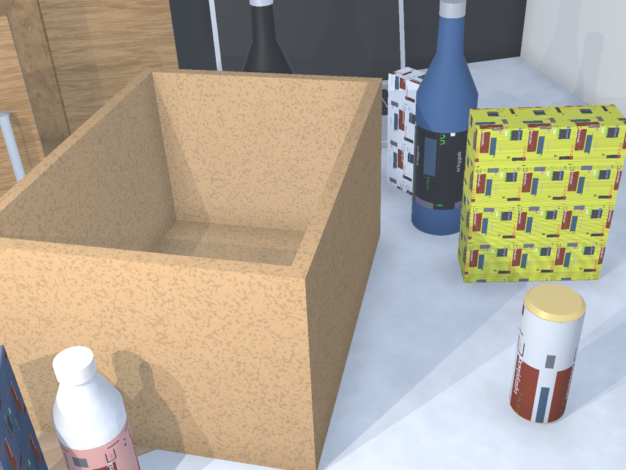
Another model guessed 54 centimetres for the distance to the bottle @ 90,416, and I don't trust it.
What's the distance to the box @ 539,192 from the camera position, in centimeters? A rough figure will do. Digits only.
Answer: 82
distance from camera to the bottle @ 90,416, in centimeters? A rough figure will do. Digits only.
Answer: 56
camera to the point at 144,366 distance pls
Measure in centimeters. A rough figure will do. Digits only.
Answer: 64
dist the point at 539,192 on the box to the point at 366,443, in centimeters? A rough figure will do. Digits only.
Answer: 34
